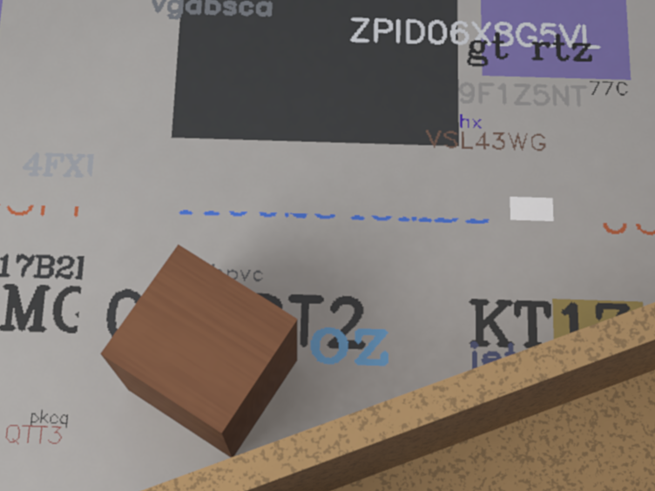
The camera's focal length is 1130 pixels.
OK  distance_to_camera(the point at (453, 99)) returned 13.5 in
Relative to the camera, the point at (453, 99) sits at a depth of 13.5 in.
